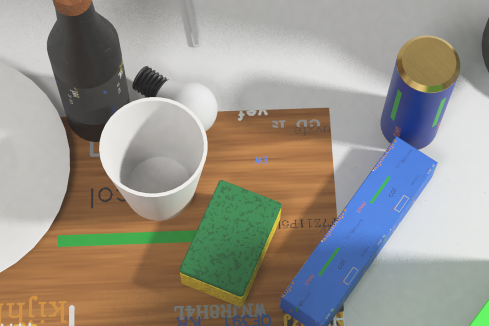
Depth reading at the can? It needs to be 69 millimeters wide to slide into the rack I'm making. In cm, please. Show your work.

Real span ~ 5.1 cm
Endpoints: (390, 84), (448, 99)
Apparent span = sqrt((448 - 390)**2 + (99 - 84)**2) = 60 px
Focal length ~ 1280 px
Distance = focal length * real span / apparent span = 1280 * 5.1 / 60 = 108.8 cm
